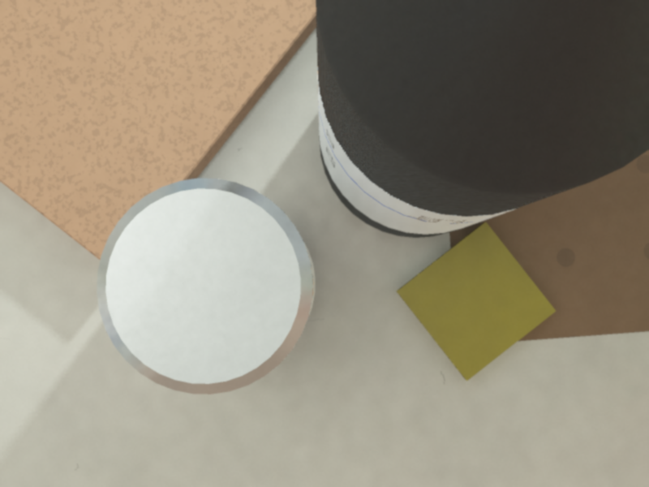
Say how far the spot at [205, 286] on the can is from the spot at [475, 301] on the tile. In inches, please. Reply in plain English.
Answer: The Euclidean distance from the spot at [205, 286] on the can to the spot at [475, 301] on the tile measures 5.9 in.
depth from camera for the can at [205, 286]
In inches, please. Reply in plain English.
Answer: The can at [205, 286] is at a depth of 13 in.
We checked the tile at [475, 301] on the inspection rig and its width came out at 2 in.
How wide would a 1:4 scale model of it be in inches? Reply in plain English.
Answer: That would be 0.5 in.
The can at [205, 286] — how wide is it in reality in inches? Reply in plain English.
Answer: Width-wise, the can at [205, 286] comes in at 2.9 in.
